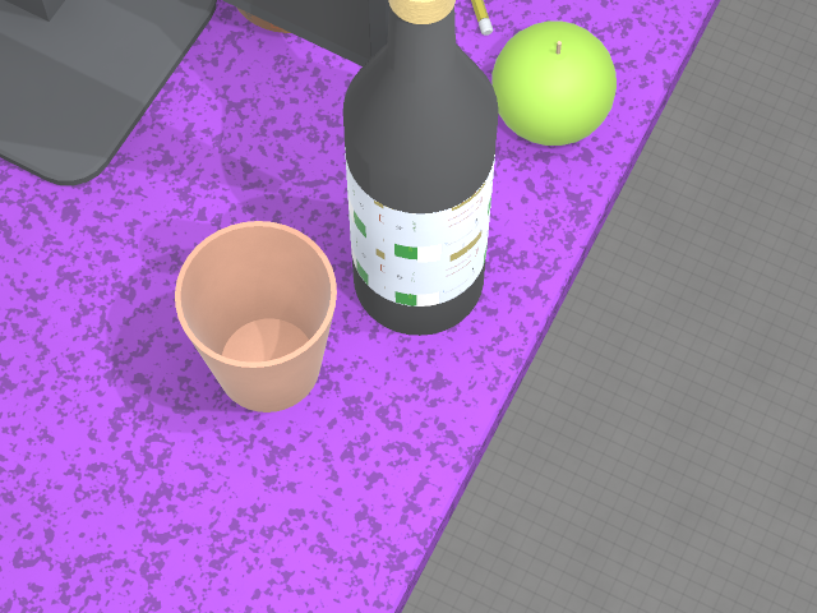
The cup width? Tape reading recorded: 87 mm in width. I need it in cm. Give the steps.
Actual size ≈ 8.7 cm (from the question)
So the width is 8.7 cm.
